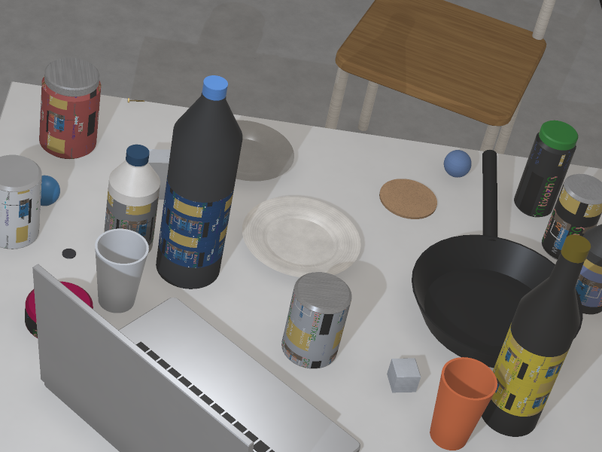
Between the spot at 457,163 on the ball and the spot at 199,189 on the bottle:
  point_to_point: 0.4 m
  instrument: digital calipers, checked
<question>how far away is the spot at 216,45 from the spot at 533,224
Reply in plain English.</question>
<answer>A string stretched from the spot at 533,224 to the spot at 216,45 would measure 1.58 m.</answer>
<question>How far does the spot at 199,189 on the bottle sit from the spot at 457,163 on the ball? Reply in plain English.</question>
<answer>The Euclidean distance from the spot at 457,163 on the ball to the spot at 199,189 on the bottle measures 0.4 m.</answer>
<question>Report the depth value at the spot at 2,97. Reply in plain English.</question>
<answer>The z-distance from the camera to the spot at 2,97 is 2.74 m.</answer>
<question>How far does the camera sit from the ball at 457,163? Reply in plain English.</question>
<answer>Along the camera's viewing axis, the ball at 457,163 is 1.58 m out.</answer>
